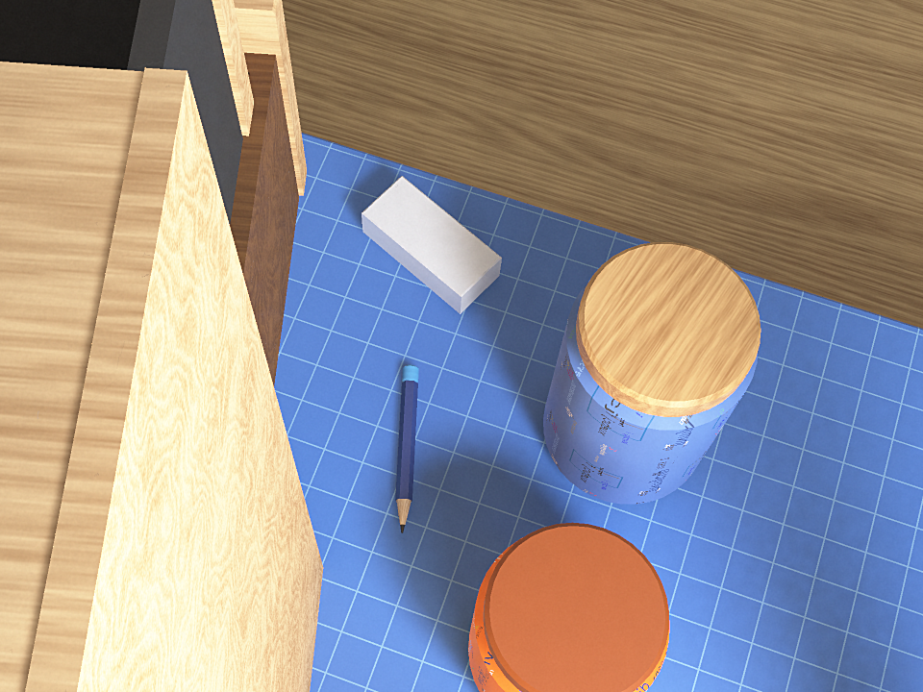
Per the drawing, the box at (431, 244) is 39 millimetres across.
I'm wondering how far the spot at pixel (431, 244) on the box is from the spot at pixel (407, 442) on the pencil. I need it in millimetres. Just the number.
116
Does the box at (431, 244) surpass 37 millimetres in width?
Yes
